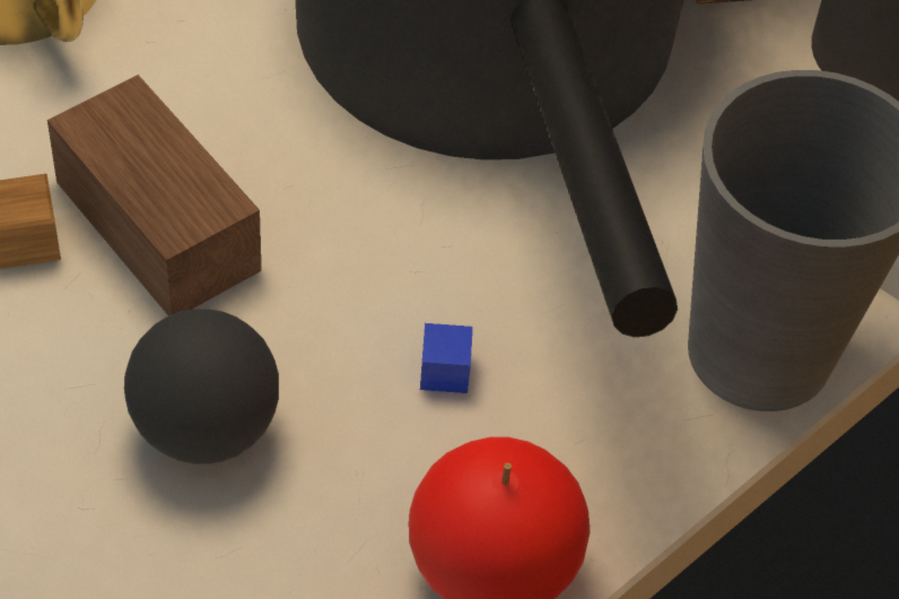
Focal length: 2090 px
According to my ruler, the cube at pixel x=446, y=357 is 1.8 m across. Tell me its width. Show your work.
1.8 m can't be right, so I'll go by the picture.
Depth ≈ 78.6 cm
Edge pixels: (423, 356), (470, 359)
Size in the image = √((470 − 423)² + (359 − 356)²) = 47 px
Real size = depth × size in the image / focal length = 78.6 × 47 / 2090 = 1.8 cm
